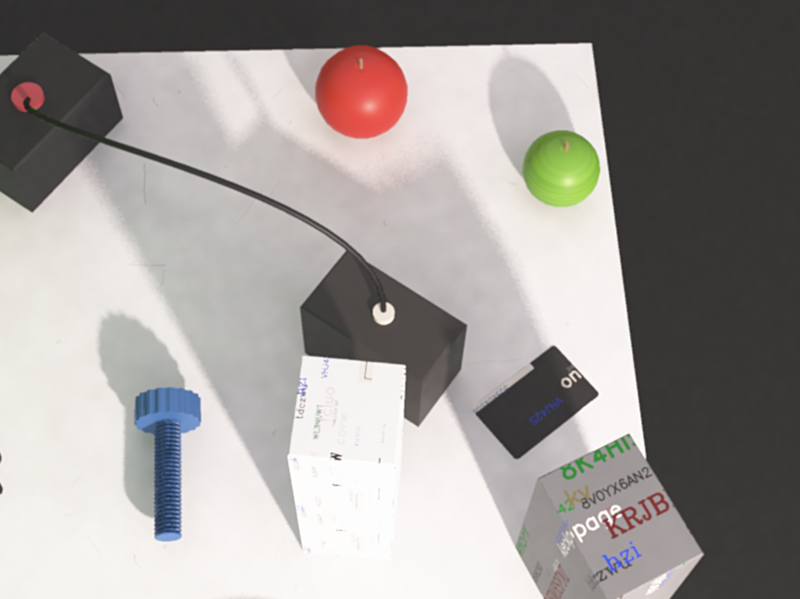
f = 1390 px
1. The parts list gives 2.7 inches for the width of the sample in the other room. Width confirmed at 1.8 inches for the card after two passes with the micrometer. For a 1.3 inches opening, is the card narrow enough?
No
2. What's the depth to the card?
About 36.3 inches
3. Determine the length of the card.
About 2.9 inches
